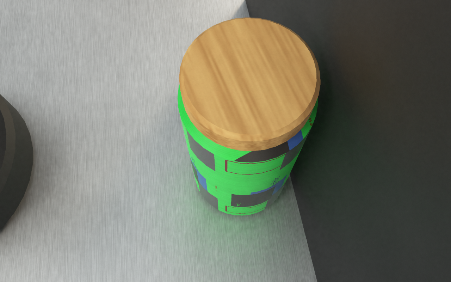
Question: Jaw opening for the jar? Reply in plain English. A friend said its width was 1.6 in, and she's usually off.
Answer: The jar has a width of 2.3 in.

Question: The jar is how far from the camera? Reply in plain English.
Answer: The camera sees the jar at a depth of 6.6 in.

